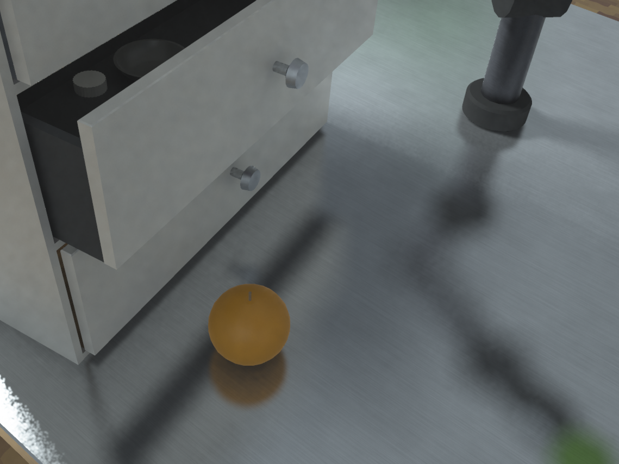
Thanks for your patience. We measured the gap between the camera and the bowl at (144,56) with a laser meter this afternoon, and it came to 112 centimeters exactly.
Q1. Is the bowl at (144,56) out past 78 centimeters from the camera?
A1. yes

